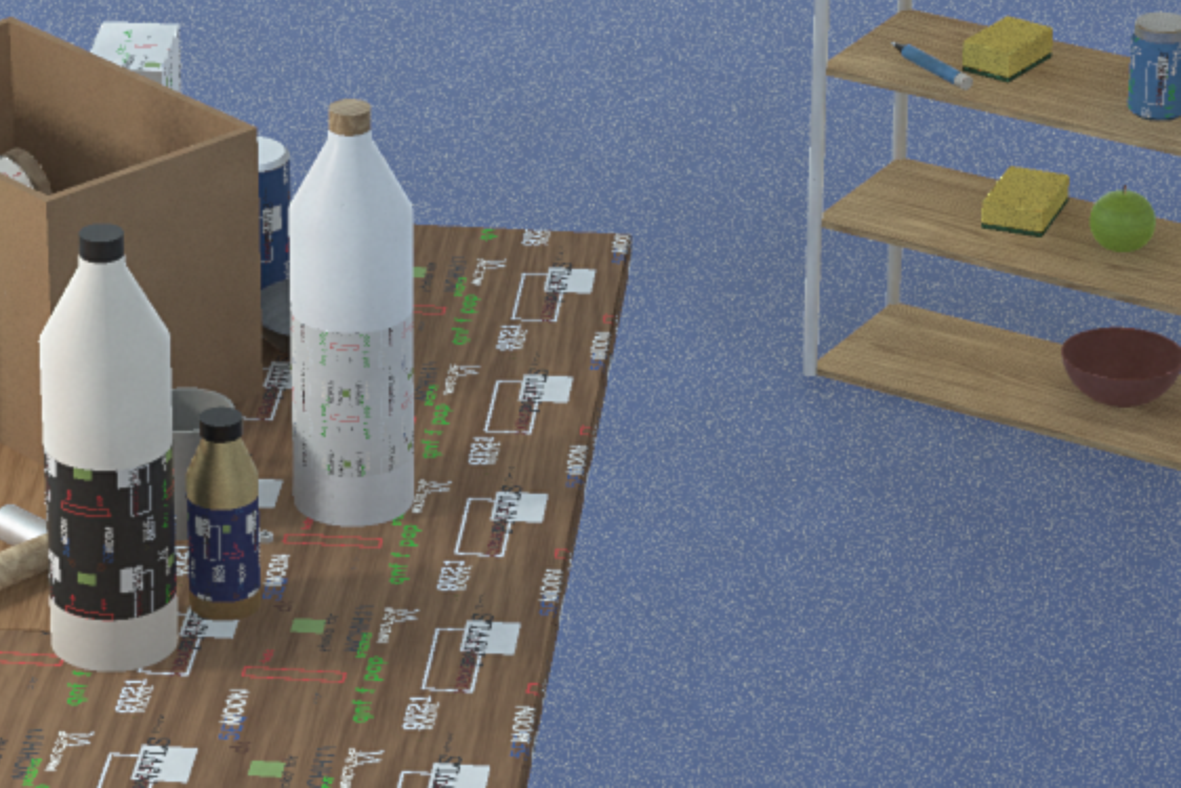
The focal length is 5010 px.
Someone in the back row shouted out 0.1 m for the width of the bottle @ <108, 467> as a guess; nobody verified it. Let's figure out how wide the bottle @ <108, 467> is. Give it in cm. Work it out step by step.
Depth ≈ 338.2 cm
Edge pixels: (45, 449), (171, 445)
Span in the image = √((171 − 45)² + (449 − 445)²) = 126 px
Real span = depth × span in the image ÷ focal length = 338.2 × 126 ÷ 5010 = 8.5 cm
